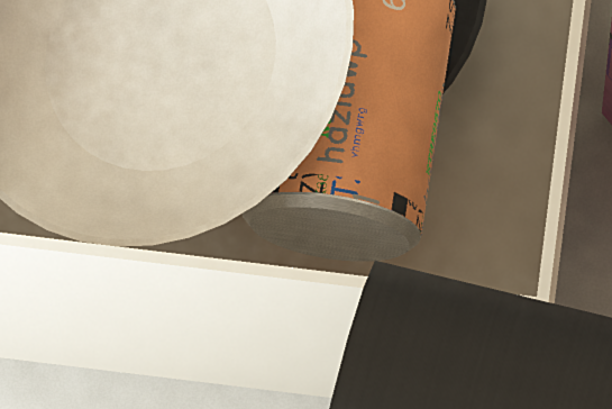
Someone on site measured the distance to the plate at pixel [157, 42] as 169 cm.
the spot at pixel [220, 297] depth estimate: 159 cm.
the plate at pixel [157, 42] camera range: 169 cm.
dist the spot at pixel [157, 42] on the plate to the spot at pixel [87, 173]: 7 cm.
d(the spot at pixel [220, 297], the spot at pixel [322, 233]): 10 cm.
